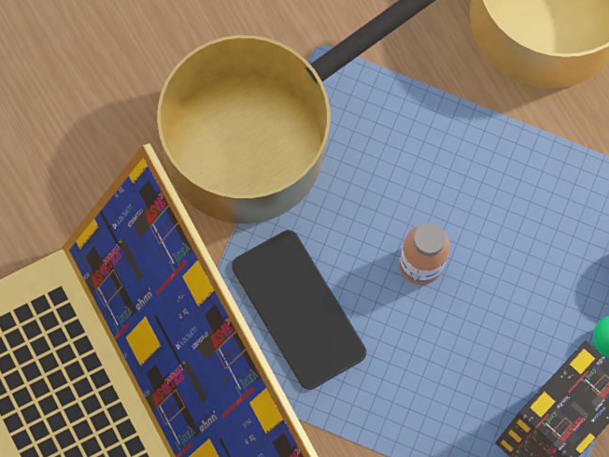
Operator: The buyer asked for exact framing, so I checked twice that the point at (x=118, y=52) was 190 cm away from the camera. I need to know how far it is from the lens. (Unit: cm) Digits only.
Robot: 190
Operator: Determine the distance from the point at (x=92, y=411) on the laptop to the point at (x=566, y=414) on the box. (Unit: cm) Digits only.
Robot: 47
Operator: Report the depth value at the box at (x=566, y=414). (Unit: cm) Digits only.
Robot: 164
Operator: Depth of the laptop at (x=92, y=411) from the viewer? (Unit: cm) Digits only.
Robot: 178
